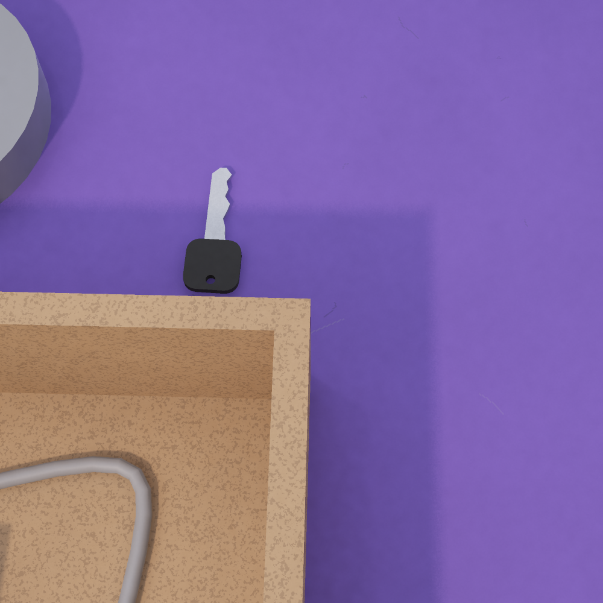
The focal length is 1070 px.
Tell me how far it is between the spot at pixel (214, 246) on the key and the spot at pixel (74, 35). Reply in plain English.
That's roughly 5 inches.

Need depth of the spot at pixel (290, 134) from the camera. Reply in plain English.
Somewhere near 18.2 inches.

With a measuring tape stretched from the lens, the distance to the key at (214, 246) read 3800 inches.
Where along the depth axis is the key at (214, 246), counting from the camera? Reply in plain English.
3800 inches can't be right. It looks like about 17.2 inches.

